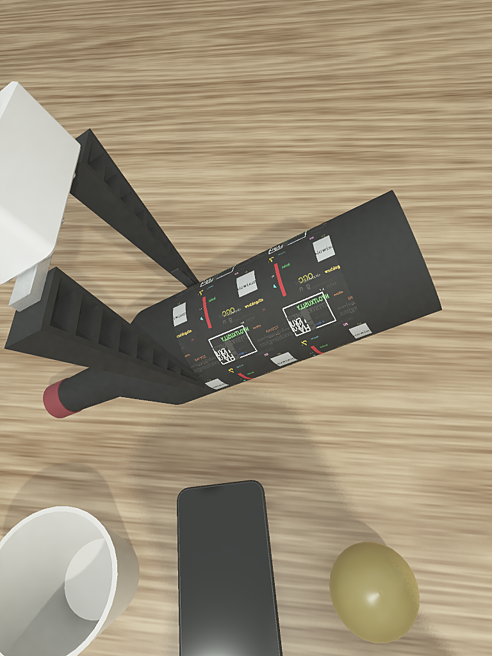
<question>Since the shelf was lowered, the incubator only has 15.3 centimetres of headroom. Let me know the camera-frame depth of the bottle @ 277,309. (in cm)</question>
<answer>24.7 cm.</answer>
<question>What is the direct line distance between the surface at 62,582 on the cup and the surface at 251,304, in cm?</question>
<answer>25.7 cm.</answer>
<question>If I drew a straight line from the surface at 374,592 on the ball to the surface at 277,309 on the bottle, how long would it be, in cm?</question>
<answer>18 cm.</answer>
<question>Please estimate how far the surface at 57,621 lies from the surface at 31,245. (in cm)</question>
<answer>26.7 cm.</answer>
